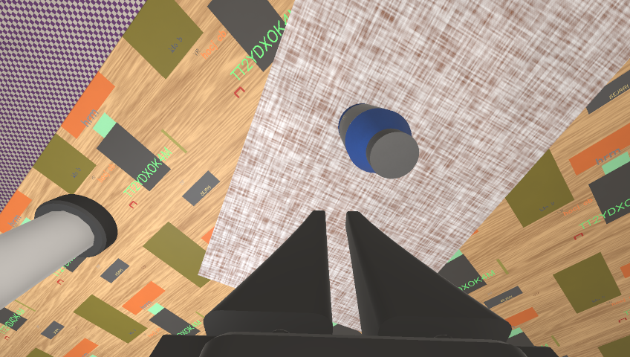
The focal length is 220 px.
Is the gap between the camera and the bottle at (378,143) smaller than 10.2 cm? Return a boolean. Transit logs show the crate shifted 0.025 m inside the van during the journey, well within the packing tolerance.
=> False.
